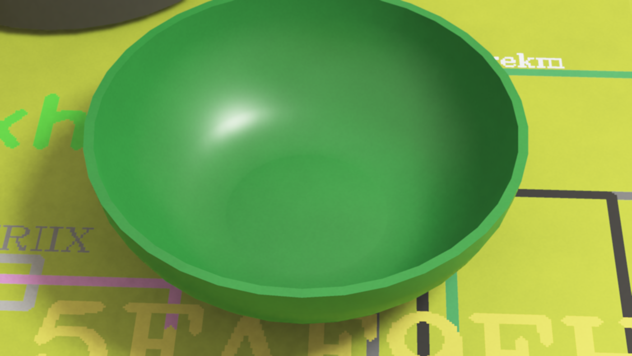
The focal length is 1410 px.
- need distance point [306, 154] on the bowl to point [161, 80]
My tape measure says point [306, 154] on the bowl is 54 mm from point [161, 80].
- 54 mm
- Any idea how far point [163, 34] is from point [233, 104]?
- about 36 mm
